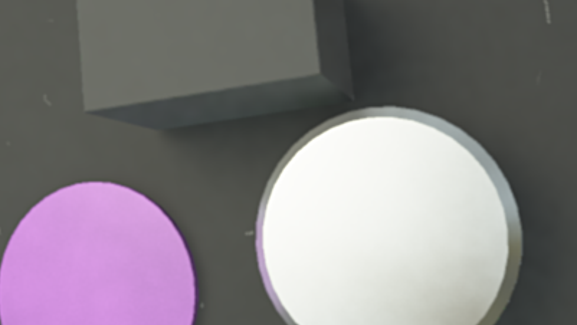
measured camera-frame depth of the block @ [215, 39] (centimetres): 22.4
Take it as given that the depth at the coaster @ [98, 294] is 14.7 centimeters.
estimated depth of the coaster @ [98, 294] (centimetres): 14.7
